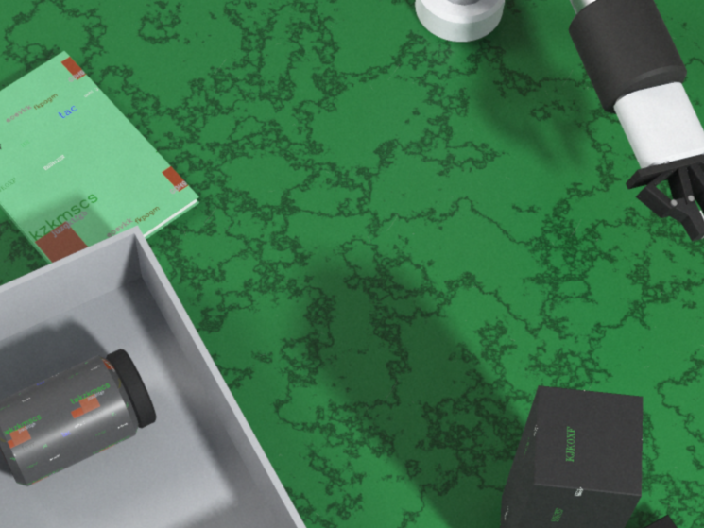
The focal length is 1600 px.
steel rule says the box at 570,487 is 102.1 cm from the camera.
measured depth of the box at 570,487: 102.1 cm.
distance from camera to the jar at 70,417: 118.3 cm.
